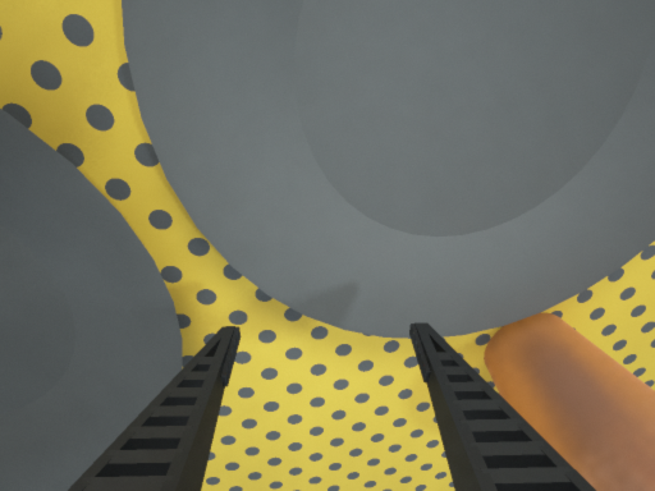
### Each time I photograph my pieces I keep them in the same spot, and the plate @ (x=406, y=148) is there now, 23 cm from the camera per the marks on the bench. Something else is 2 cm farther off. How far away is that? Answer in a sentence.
Going by the figure you gave, it's 25 cm.

